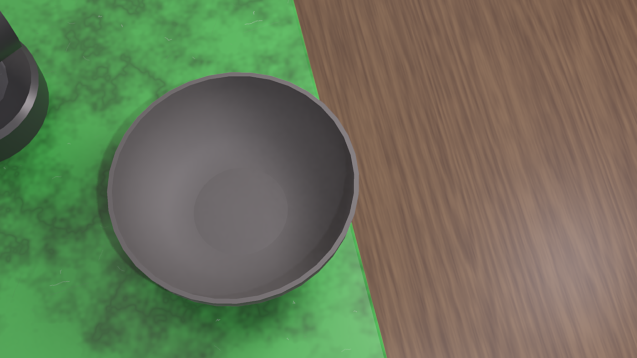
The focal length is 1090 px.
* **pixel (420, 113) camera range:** 173.6 cm
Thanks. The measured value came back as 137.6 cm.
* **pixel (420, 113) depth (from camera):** 137.6 cm
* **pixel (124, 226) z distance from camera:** 55.3 cm
